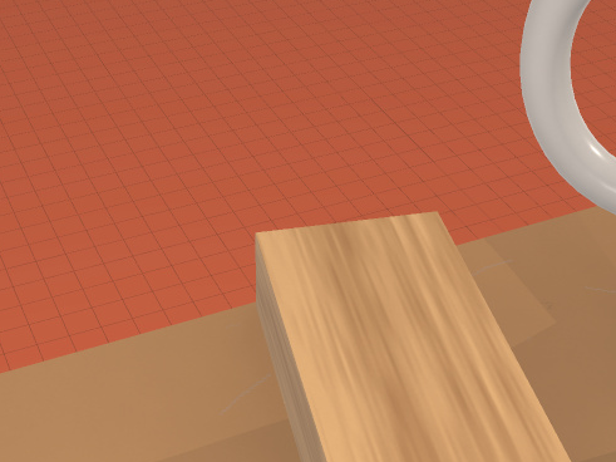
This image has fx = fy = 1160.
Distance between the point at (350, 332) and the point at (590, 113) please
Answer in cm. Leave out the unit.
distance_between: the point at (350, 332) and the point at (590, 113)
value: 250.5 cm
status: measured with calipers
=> 250.5
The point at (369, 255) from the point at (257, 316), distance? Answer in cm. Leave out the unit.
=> 3.7
